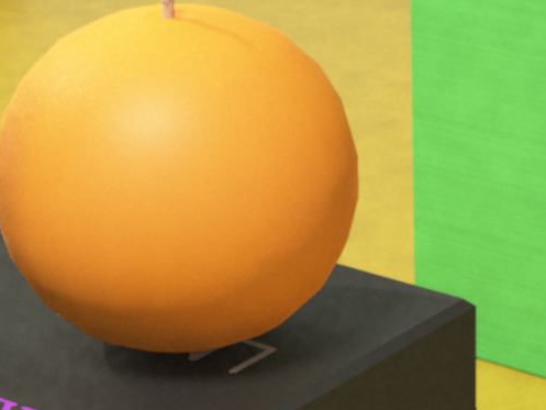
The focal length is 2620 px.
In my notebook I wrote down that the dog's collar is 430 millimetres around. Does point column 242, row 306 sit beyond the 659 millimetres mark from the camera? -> no
